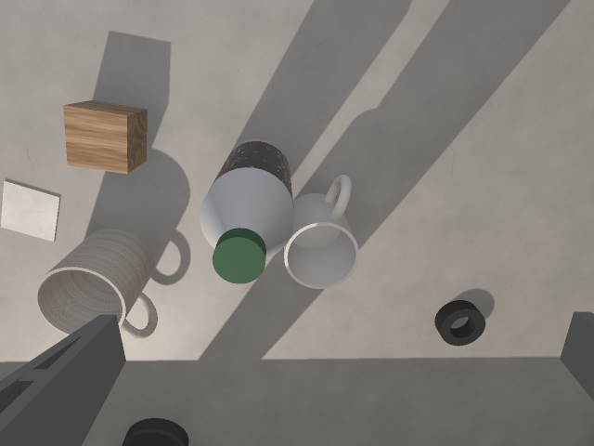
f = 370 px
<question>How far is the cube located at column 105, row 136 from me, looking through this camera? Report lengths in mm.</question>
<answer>321 mm</answer>
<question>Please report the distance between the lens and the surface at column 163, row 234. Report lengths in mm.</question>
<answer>416 mm</answer>
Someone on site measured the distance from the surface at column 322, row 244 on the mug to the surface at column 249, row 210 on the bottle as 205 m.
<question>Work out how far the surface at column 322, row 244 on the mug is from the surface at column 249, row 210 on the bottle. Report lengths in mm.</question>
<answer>It looks closer to 205 mm, so I'd double-check that 205 m.</answer>
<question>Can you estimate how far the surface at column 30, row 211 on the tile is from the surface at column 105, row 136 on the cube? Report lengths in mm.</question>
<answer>154 mm</answer>
